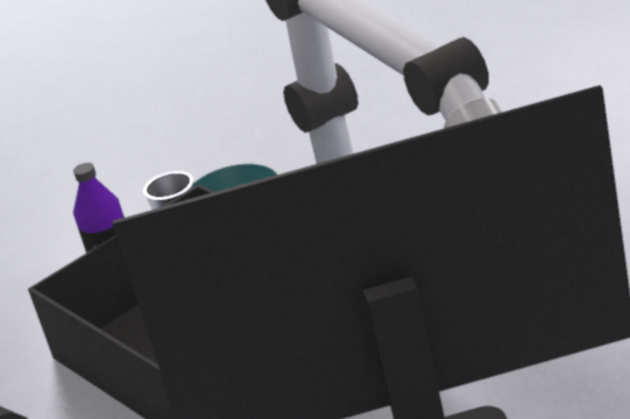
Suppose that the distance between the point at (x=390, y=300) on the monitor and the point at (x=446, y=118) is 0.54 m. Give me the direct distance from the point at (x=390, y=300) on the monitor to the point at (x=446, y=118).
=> 0.54 m
